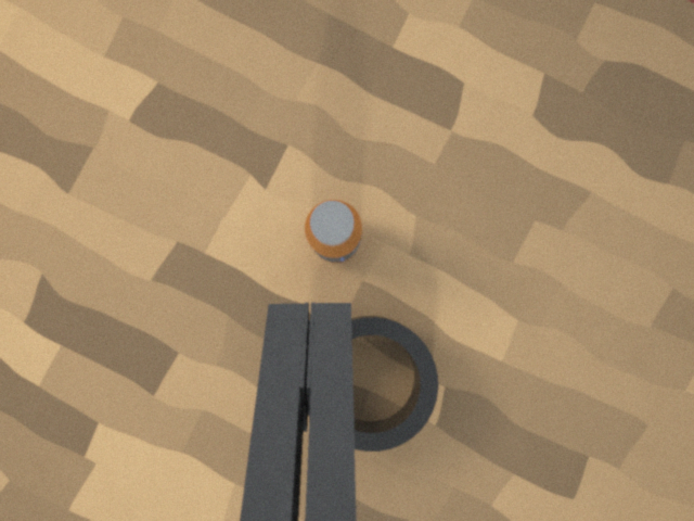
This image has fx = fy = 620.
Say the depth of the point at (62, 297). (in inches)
21.2
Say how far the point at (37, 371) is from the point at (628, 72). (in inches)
22.7
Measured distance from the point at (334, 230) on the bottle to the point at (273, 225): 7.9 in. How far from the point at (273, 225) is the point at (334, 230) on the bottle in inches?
7.9
